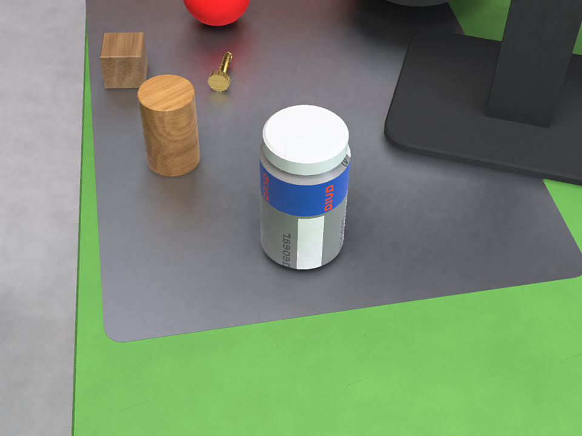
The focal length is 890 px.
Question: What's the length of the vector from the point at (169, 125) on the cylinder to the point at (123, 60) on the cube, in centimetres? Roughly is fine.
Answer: about 13cm

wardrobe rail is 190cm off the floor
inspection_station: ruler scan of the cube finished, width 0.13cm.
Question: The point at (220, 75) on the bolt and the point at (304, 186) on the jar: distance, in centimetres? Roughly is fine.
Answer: about 24cm

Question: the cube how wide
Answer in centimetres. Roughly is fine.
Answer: 0.13cm can't be right. It looks like about 4cm.

